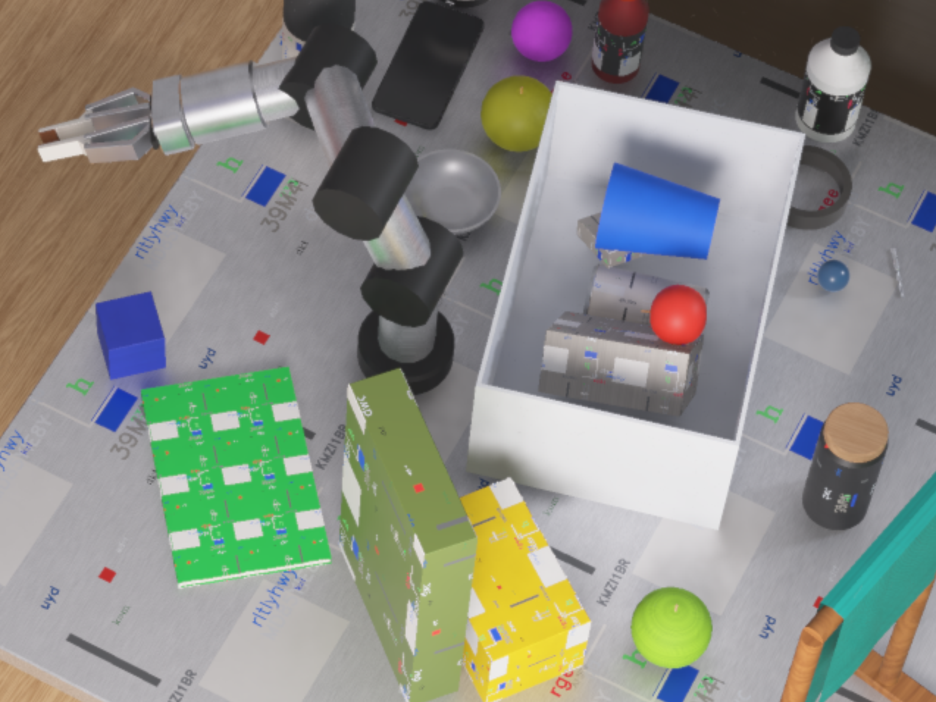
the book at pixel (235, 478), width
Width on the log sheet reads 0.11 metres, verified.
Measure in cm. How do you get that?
Real size = 11.0 cm, as given
So the width is 11.0 cm.
